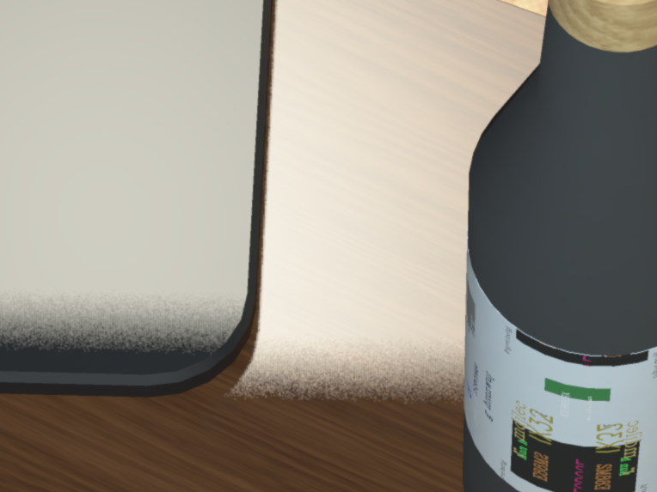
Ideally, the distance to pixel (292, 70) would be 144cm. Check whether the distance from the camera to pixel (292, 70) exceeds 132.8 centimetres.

No.

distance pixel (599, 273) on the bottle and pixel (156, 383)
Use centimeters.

Roughly 17.8 centimetres.

